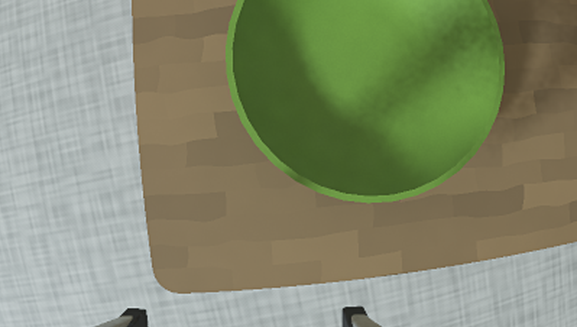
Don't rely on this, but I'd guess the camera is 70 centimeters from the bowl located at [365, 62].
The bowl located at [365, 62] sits 22 centimeters from the camera.
